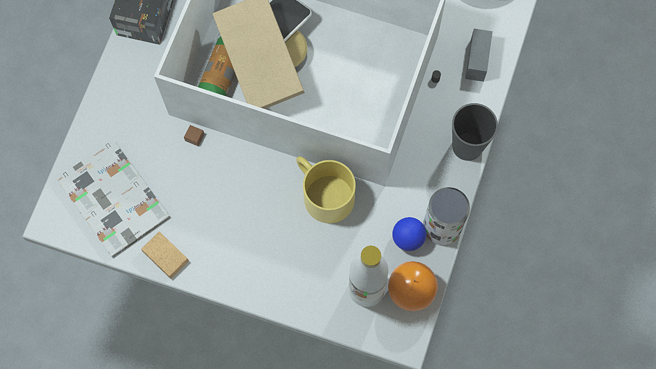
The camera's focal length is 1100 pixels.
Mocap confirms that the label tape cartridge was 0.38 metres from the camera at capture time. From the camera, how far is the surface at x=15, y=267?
2.66 metres
